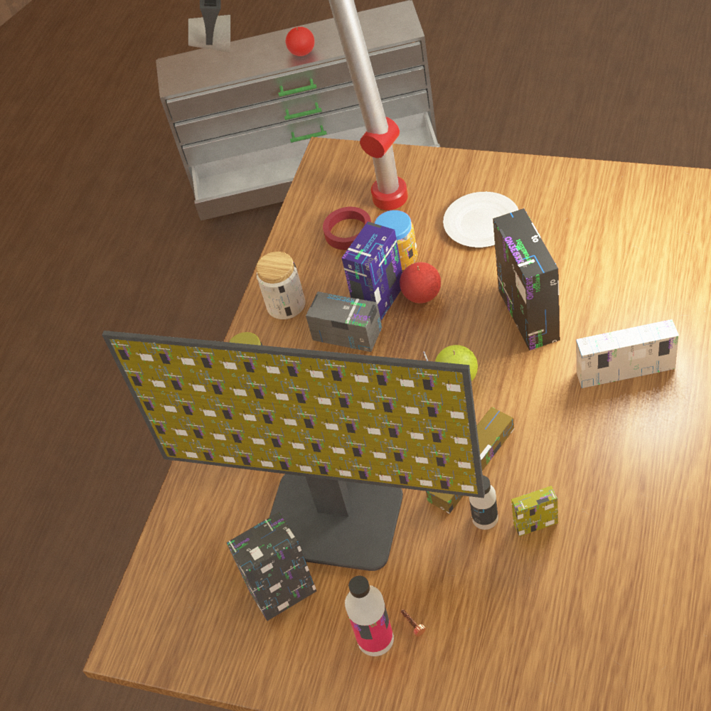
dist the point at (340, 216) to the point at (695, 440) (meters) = 0.86
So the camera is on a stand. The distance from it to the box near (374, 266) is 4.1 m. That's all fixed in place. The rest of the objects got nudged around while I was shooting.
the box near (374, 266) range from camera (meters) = 4.1
